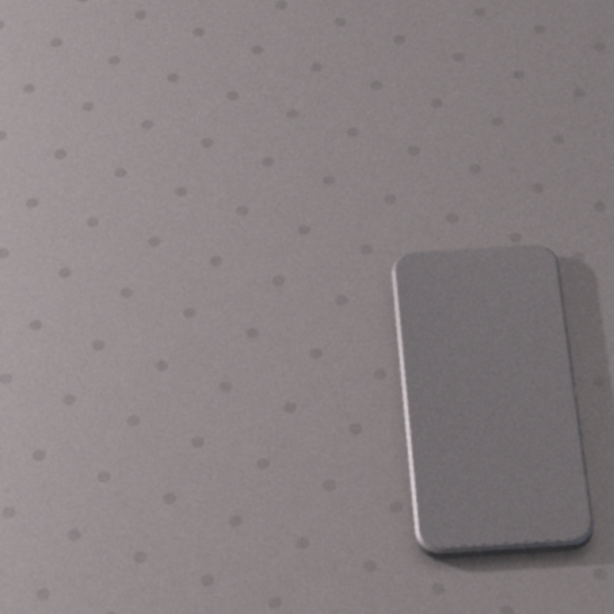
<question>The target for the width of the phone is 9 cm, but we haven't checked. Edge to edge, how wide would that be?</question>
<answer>7.6 cm.</answer>
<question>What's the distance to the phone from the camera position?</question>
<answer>119.6 cm.</answer>
